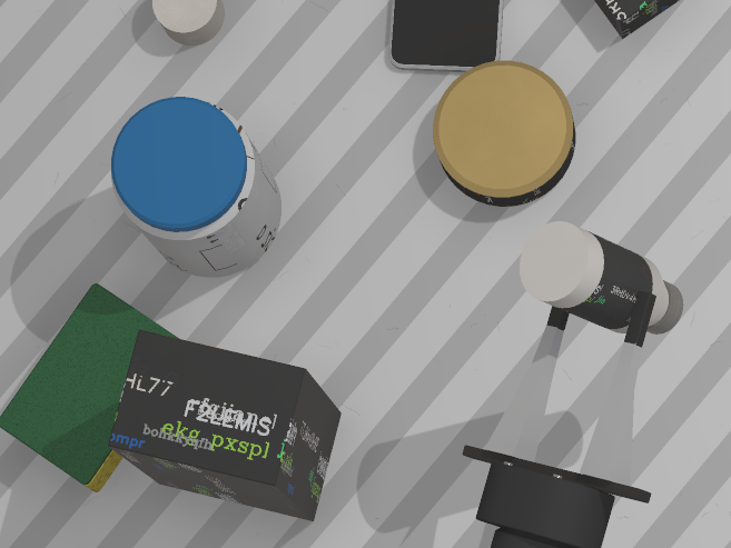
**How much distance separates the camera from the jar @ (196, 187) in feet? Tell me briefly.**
About 6.1 ft.

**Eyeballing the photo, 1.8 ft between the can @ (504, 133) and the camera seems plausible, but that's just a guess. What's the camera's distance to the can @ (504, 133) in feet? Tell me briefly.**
Looks like 6.4 ft.

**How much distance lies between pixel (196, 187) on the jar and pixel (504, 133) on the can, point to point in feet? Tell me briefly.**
About 0.7 ft, straight-line.

